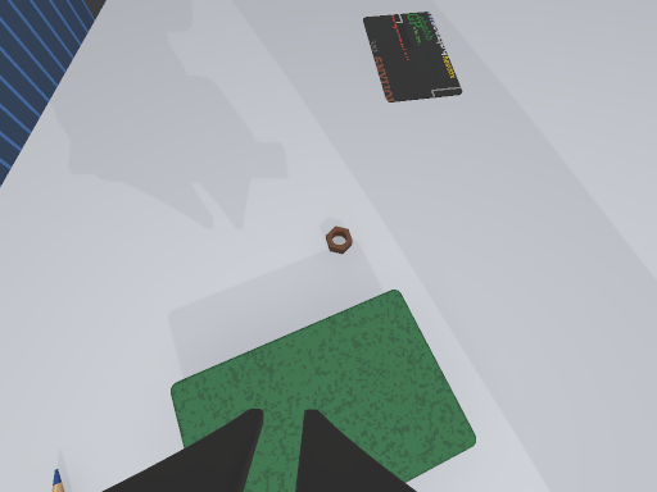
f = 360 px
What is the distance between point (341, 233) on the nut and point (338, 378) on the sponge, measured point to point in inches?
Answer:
3.2in
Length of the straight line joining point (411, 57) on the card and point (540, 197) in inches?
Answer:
5.3in
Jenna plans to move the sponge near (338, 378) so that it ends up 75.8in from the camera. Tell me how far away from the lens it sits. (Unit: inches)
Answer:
5.7in
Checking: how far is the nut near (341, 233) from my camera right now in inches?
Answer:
7.8in
